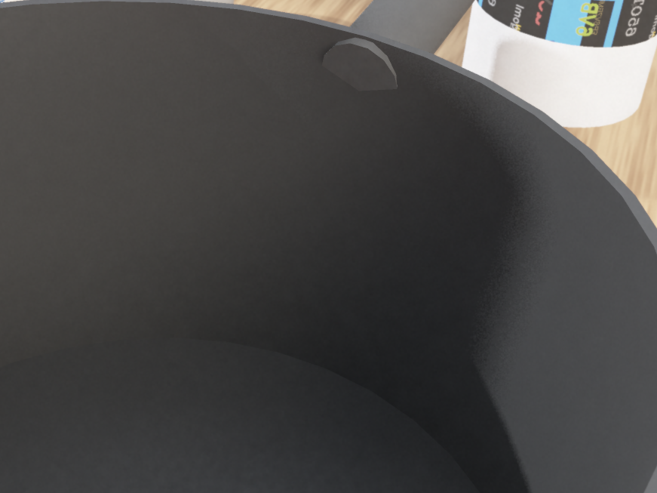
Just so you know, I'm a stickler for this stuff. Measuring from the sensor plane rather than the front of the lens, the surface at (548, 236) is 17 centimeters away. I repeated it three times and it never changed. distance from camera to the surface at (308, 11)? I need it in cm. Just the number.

39.6

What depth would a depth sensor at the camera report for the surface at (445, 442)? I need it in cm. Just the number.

21.5

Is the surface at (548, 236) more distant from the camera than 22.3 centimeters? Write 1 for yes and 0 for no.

0

